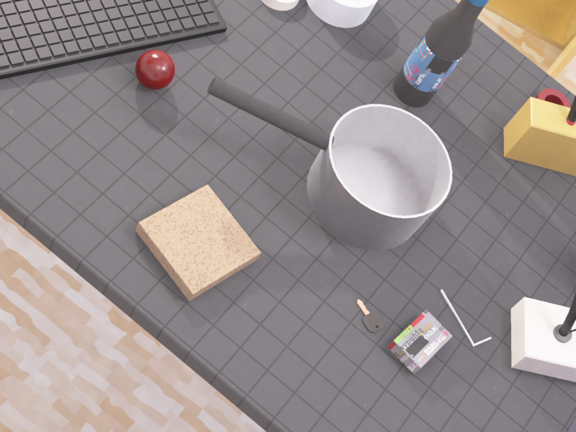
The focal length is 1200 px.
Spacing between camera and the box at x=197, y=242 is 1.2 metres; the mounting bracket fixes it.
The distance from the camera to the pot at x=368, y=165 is 1.33 metres.
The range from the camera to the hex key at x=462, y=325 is 1.27 metres.
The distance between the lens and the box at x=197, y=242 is 1.2 metres.
